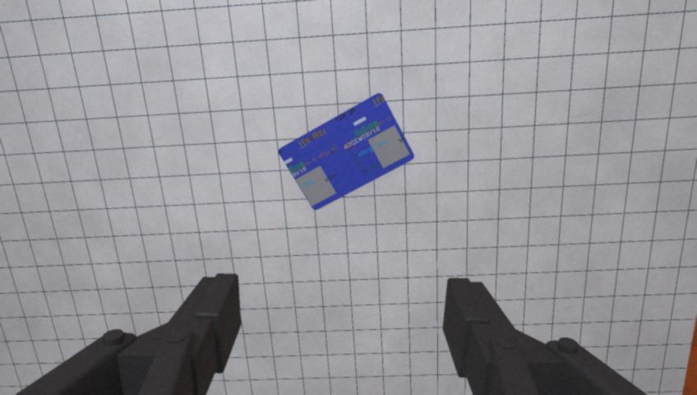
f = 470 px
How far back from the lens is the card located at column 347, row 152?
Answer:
I'd say 33.8 centimetres.
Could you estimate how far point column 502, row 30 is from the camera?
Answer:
Somewhere near 31 centimetres.
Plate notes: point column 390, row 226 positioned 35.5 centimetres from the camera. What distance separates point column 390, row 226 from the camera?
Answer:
You said it's 35.5 centimetres.
